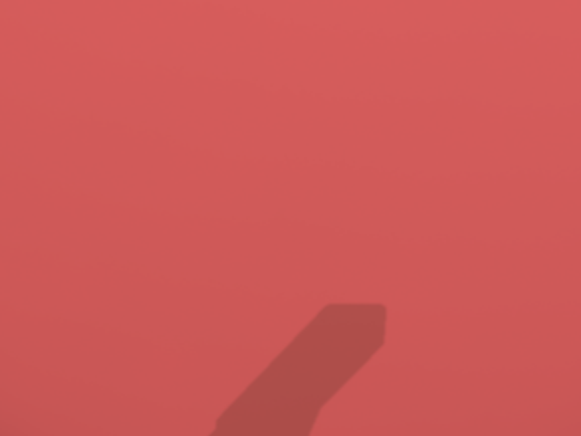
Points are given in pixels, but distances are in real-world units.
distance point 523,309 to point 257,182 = 2 inches.
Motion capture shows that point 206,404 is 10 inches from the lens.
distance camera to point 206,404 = 10 inches.
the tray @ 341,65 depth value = 8 inches.
